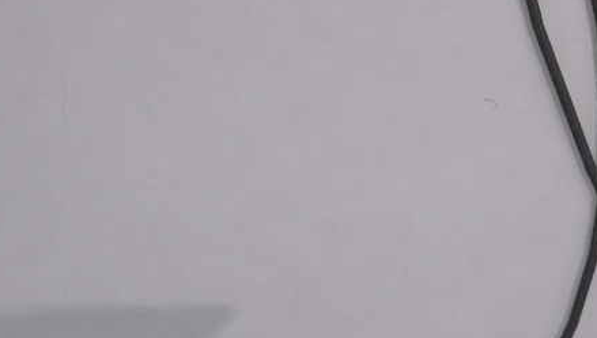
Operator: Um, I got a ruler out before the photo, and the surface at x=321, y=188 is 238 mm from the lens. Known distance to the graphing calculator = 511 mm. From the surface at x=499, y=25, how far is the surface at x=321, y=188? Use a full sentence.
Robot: As the crow flies, the surface at x=499, y=25 to the surface at x=321, y=188 is 78 mm.
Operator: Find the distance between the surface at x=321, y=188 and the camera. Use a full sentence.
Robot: The depth at the surface at x=321, y=188 is 238 mm.
